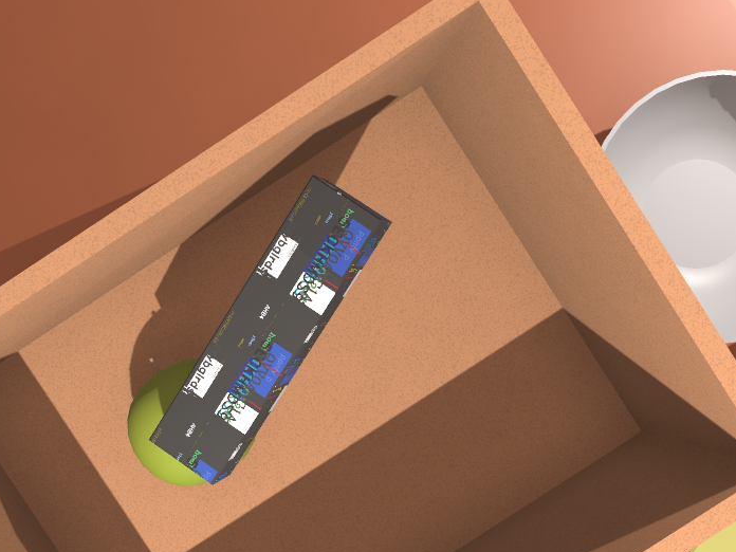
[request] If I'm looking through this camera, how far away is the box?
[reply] roughly 695 mm
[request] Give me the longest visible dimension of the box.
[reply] roughly 180 mm
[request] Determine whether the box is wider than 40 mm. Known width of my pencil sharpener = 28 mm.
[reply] yes
